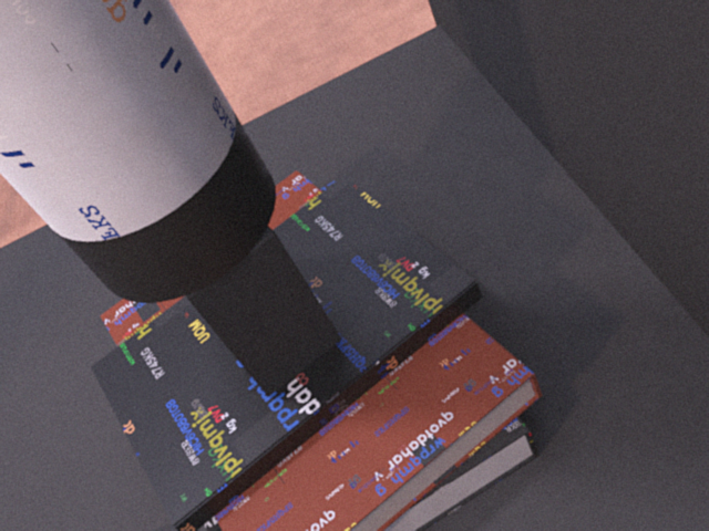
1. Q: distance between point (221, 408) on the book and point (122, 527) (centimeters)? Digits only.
10.7
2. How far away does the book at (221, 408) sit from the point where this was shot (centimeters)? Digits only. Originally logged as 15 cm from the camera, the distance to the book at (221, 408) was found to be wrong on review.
38.6
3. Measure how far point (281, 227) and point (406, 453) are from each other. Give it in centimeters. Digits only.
16.2
